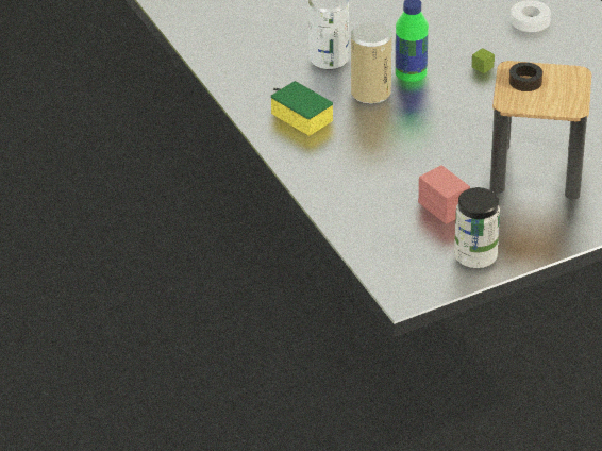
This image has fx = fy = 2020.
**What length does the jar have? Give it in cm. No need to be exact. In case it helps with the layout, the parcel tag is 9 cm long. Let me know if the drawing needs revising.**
12 cm

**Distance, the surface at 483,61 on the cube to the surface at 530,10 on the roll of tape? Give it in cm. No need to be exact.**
19 cm

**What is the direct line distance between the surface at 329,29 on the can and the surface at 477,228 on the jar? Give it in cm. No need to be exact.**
55 cm

